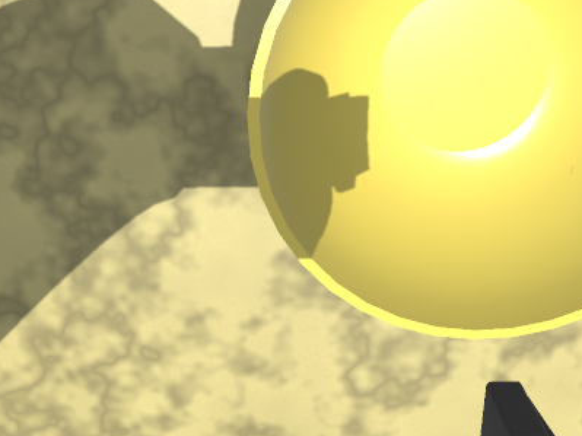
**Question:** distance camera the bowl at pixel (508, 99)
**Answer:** That's 26 cm.

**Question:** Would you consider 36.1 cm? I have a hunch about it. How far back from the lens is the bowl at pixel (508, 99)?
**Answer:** About 26 cm from the camera.

